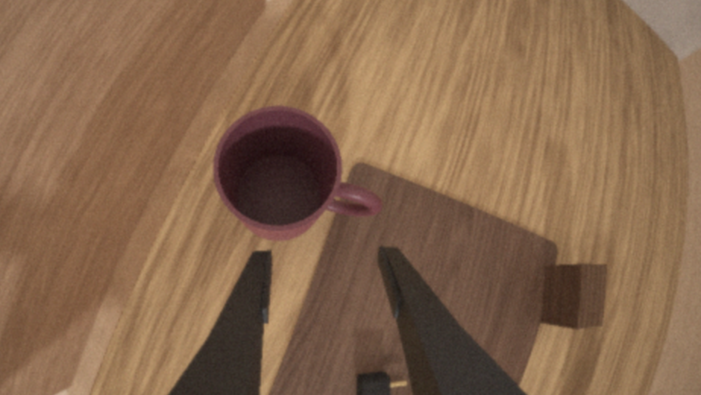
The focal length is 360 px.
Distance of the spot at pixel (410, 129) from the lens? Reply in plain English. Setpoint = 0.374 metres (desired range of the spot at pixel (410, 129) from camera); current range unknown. The depth is 0.335 metres.
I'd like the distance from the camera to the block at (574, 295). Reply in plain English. Its depth is about 0.285 metres.
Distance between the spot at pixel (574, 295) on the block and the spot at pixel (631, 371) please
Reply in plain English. My estimate is 0.235 metres.
